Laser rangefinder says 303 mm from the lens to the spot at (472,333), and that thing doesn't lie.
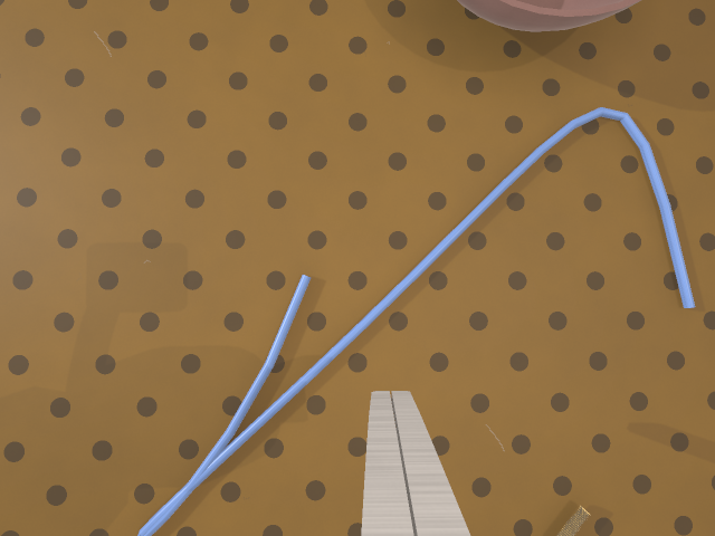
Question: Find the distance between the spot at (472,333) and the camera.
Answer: 303 mm.

